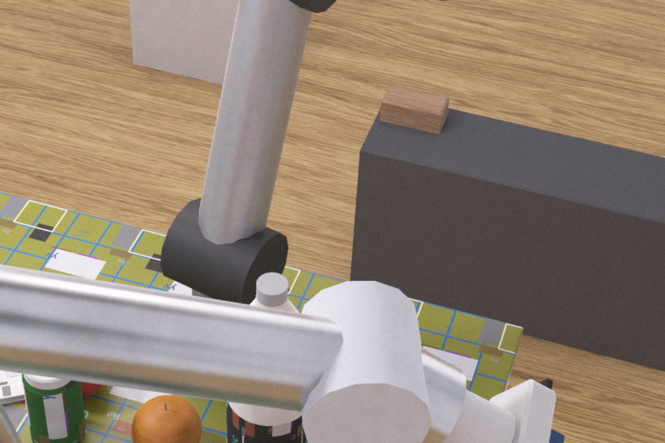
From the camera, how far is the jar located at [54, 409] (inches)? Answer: 58.4 inches
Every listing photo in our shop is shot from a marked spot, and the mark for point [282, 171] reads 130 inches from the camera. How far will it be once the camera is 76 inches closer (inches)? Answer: 54 inches
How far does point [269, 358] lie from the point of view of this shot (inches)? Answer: 40.2 inches
